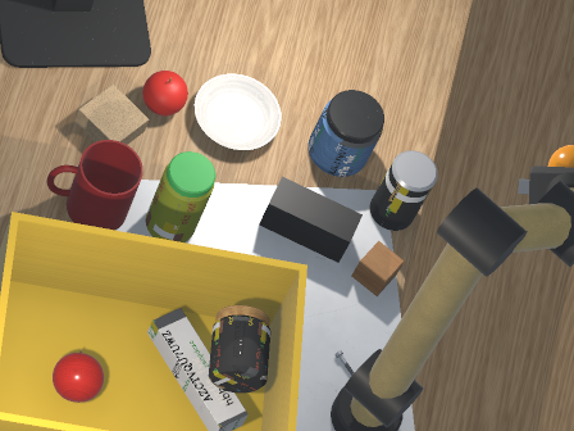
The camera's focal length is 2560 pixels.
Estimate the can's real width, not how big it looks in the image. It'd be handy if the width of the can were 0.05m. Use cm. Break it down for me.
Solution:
Depth ~ 357.1 cm
Edge pixels: (384, 179), (423, 201)
Span in the image = sqrt((423 - 384)**2 + (201 - 179)**2) = 45 px
True span = depth * span in the image / focal length = 357.1 * 45 / 2560 = 6.3 cm
